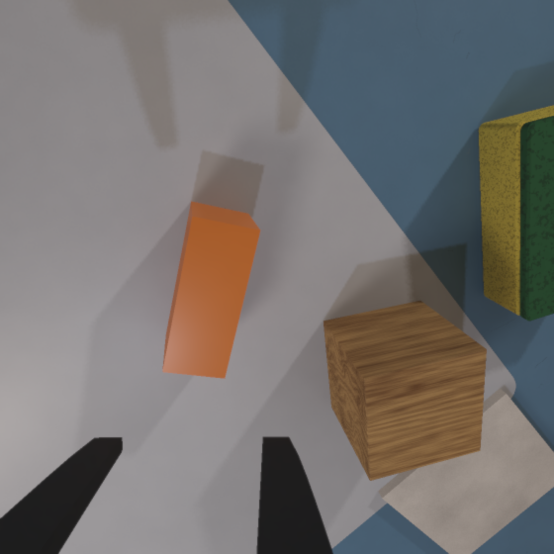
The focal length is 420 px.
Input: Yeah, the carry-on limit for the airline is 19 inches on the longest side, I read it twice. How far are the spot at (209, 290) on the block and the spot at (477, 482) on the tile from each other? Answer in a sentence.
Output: It's about 9.7 inches.
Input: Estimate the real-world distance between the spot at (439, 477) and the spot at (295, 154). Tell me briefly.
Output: 9.2 inches or so.
